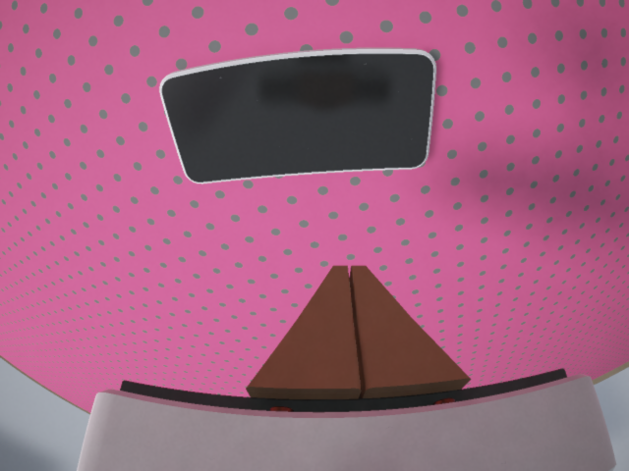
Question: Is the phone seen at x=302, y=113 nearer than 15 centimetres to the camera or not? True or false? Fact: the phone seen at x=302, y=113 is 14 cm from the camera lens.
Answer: True.

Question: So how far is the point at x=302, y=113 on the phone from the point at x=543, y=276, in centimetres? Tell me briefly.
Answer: Straight-line distance, the point at x=302, y=113 on the phone to the point at x=543, y=276: 24.7 centimetres.

